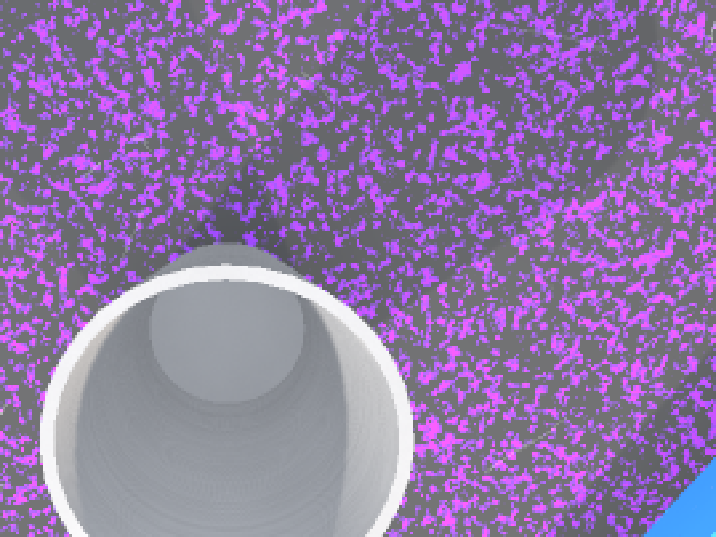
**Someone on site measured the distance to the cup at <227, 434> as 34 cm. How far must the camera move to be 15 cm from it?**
19 cm

